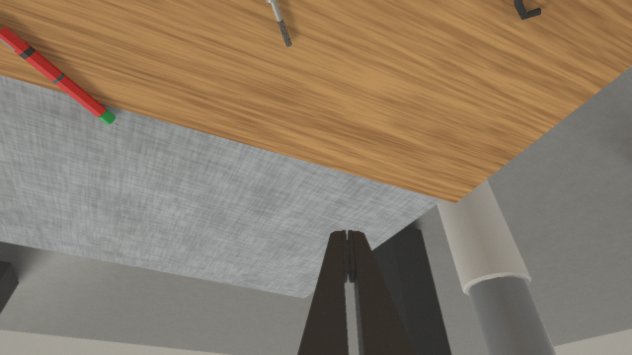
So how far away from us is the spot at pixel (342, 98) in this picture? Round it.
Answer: 24 centimetres.
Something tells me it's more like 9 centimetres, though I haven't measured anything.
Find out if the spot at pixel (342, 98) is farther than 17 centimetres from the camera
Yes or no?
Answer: Yes.
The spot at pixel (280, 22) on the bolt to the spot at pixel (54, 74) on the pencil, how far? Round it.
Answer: 15 centimetres.
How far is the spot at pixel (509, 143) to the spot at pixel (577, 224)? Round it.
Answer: 200 centimetres.
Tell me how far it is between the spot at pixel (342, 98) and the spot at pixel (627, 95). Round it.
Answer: 142 centimetres.
